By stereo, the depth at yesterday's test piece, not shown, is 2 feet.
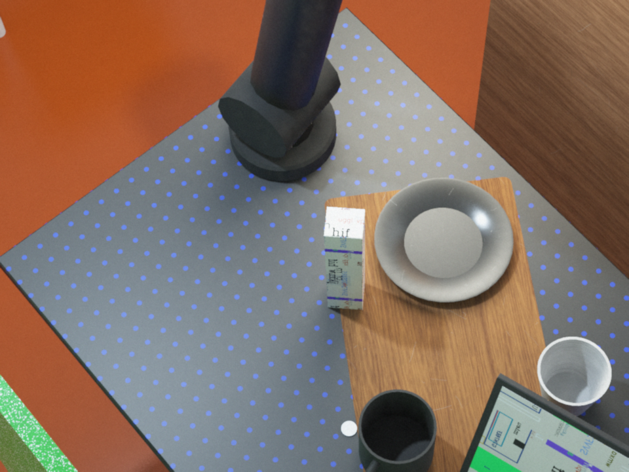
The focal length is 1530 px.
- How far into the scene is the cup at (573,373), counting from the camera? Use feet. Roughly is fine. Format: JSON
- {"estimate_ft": 6}
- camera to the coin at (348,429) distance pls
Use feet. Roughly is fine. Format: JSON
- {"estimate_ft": 6}
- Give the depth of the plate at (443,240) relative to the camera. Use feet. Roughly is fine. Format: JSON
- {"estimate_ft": 6}
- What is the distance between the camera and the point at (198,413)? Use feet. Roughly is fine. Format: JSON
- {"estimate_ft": 6}
